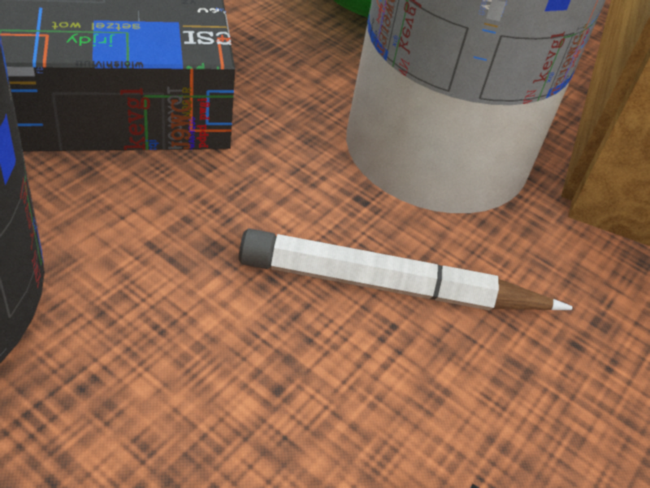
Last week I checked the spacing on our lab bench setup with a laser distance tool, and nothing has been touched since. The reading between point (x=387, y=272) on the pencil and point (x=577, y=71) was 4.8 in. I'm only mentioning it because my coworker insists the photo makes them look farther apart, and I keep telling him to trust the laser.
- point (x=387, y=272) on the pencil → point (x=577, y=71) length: 4.8 in
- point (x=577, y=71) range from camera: 9.8 in
